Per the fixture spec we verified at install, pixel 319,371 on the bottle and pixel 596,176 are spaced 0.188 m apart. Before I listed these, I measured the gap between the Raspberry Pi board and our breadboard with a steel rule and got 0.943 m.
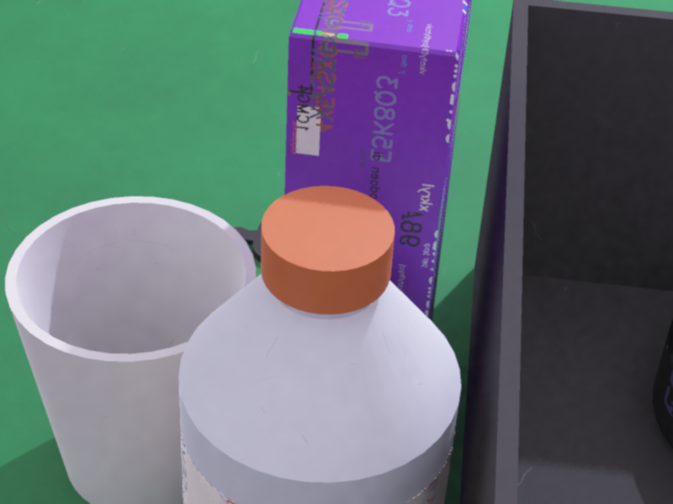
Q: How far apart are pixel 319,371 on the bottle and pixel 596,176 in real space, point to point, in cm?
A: 18.8 cm
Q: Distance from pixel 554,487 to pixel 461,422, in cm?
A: roughly 3.6 cm
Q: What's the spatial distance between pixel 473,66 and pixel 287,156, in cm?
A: roughly 27.3 cm
